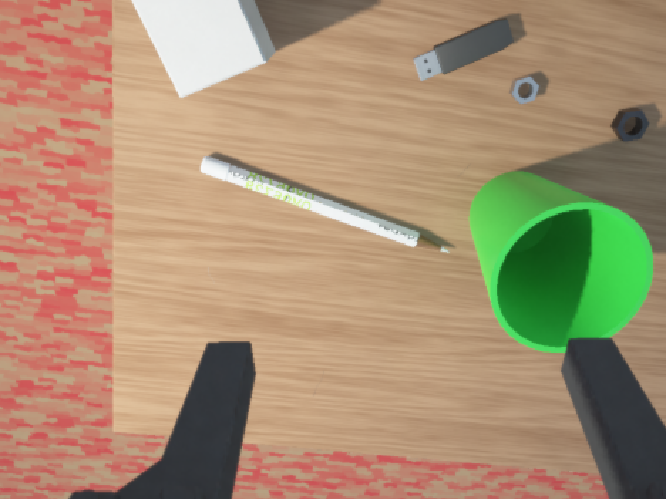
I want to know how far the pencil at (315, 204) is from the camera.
about 34.7 cm
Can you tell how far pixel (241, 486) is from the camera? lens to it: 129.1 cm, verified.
129.1 cm
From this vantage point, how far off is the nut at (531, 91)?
about 33.7 cm
